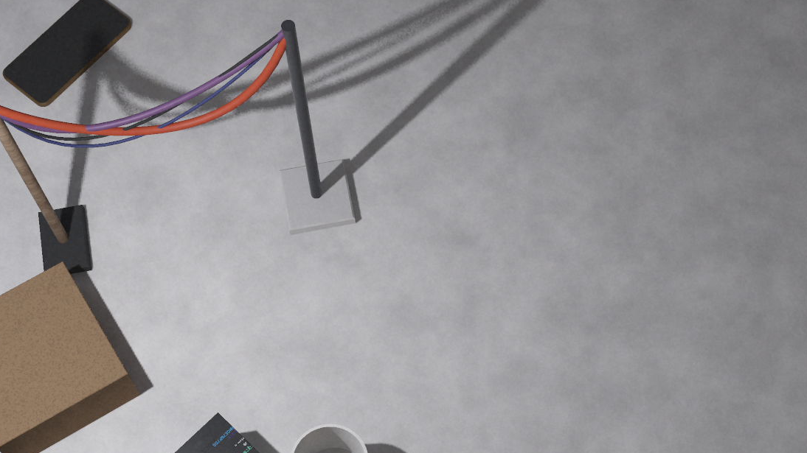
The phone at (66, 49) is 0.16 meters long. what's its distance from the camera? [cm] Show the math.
Actual size = 16.0 cm (given)
Endpoints: (21, 91), (112, 7)
Size in pixels = sqrt((112 - 21)^2 + (91 - 7)^2) = 124 px
Focal length ≈ 1430 px
Depth = focal length * actual size / size in pixels = 1430 * 16.0 / 124 = 184.5 cm
